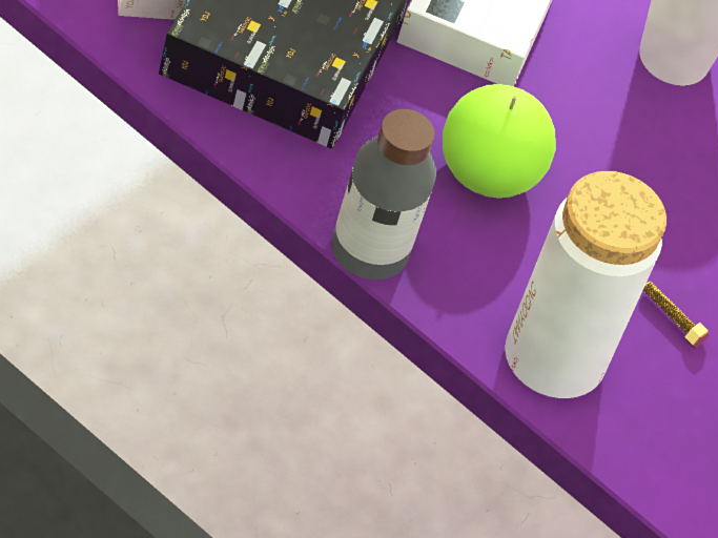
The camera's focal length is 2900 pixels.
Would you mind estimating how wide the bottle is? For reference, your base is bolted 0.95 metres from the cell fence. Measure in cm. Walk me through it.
Distance ~ 165.0 cm
Edge pixels: (348, 181), (426, 206)
Size in the image = sqrt((426 - 348)**2 + (206 - 181)**2) = 82 px
True size = distance * size in the image / focal length = 165.0 * 82 / 2900 = 4.7 cm
